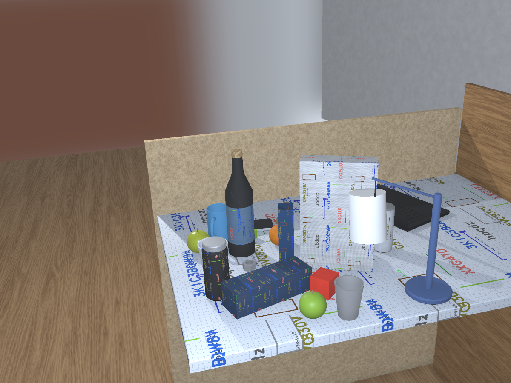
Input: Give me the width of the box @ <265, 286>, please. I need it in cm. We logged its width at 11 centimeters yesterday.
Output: 11 centimeters.
